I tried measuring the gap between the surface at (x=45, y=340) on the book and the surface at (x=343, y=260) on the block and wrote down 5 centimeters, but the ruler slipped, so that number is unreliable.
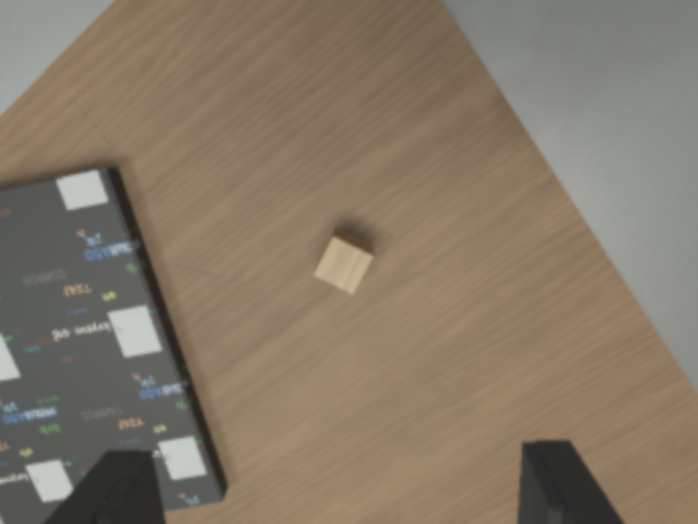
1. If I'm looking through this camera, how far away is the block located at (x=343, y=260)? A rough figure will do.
Somewhere near 25 centimeters.
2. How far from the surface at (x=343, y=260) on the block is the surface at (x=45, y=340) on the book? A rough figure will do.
About 15 centimeters apart.
